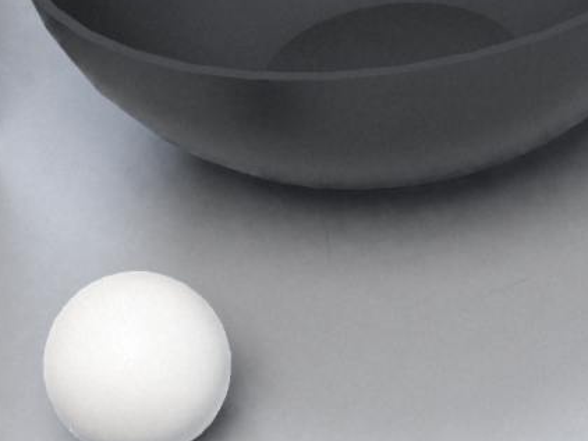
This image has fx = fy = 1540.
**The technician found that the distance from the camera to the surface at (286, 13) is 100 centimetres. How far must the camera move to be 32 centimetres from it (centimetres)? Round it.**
68

